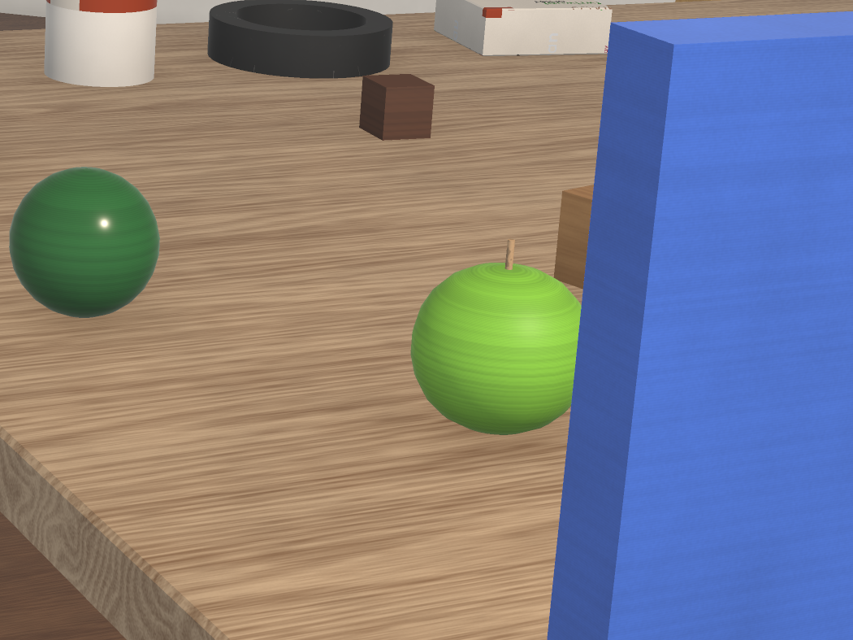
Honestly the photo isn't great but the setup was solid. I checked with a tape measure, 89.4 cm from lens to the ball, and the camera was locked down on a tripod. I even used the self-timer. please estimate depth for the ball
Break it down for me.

Distance from the camera: about 89.4 cm, as given
Answer: 89.4 cm
